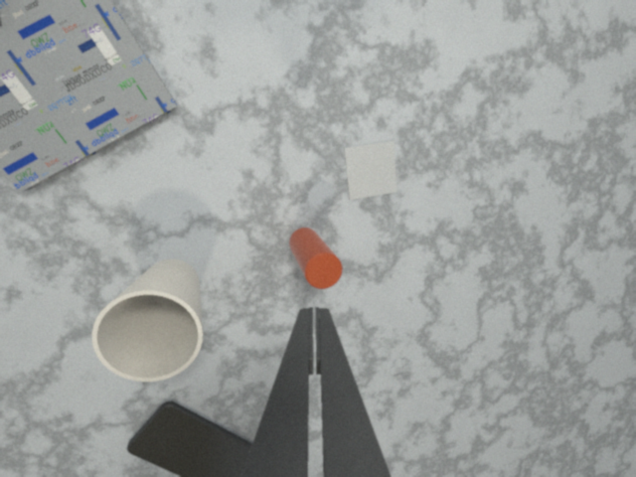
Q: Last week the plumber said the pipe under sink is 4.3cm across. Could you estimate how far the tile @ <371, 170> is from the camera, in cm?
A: 35.7cm
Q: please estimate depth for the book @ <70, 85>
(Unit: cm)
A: 27.1cm
